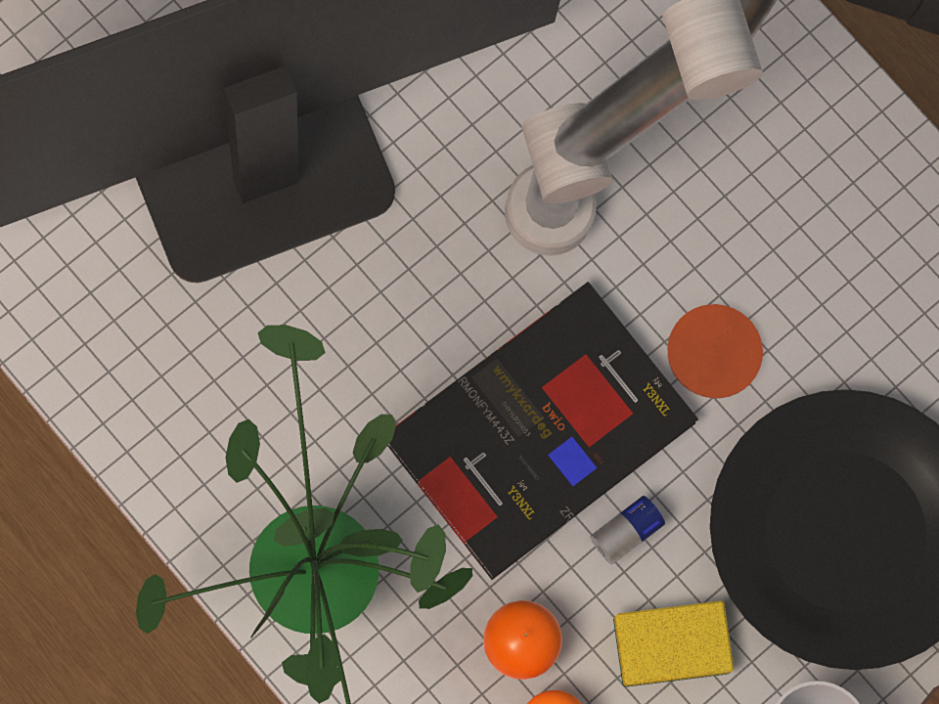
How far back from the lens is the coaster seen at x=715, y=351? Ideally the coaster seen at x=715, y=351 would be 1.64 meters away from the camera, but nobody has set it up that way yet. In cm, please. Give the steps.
Actual span: about 8.8 cm
Endpoints: (667, 351), (762, 351)
Span in pixels = 762 - 667 = 95 px
Focal length: about 2760 px
Distance from the camera = focal length * actual span / span in pixels = 2760 * 8.8 / 95 = 255.7 cm
